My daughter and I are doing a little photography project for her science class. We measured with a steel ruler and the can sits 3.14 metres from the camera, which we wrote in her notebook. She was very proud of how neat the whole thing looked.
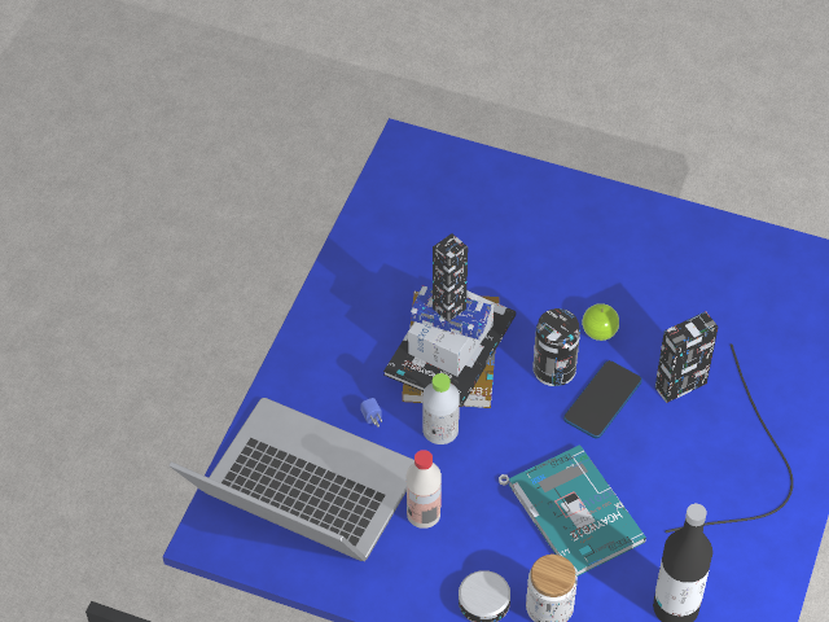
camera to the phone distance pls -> The camera is 3.4 metres from the phone.
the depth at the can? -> Based on your figure, 3.14 metres.
